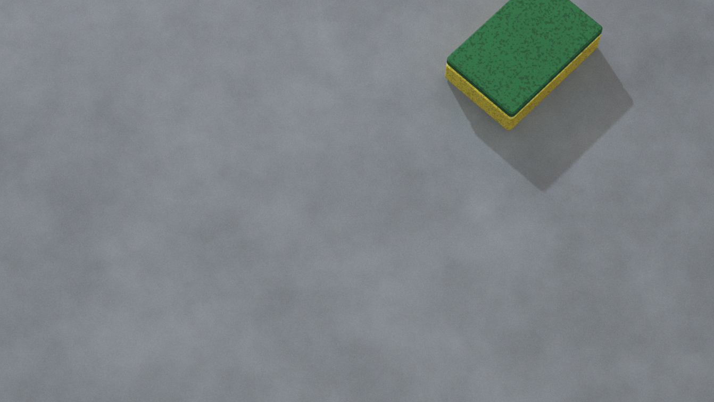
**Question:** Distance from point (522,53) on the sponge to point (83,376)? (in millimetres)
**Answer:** about 341 mm

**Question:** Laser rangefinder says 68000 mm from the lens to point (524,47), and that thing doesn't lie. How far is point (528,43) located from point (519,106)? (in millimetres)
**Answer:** about 46 mm

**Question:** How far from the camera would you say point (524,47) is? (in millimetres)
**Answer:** About 1152 mm, going by the photo. Is 68000 mm a typo?

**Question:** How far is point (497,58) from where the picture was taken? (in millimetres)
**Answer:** about 1148 mm

